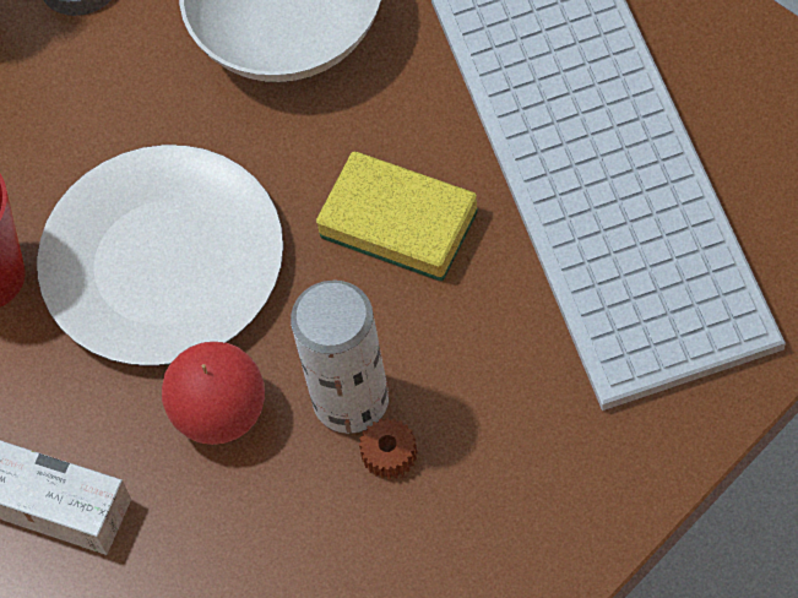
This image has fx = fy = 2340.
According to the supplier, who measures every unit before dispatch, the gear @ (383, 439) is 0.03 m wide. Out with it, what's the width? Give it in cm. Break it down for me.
Actual size = 3.0 cm, as given
No estimate is needed, so the answer is 3.0 cm.
